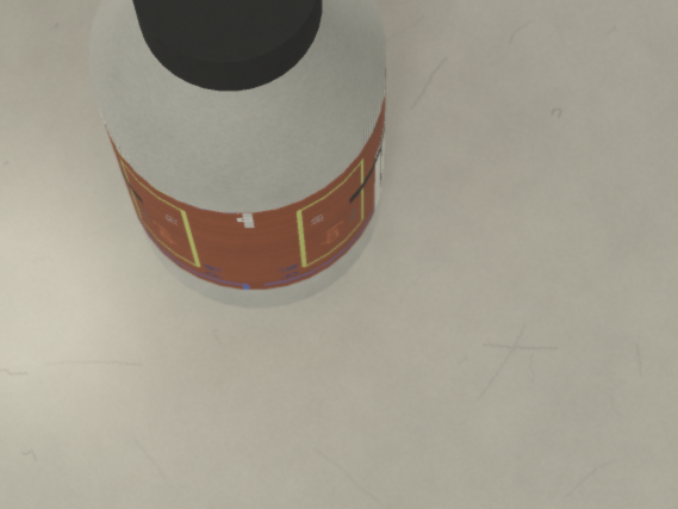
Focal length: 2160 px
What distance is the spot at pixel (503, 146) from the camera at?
0.448 metres

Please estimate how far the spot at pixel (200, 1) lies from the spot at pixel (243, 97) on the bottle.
0.02 metres

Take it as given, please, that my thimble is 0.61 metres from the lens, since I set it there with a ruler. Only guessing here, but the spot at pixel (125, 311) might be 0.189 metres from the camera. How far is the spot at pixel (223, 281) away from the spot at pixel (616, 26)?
0.103 metres

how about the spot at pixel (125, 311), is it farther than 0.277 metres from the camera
Yes

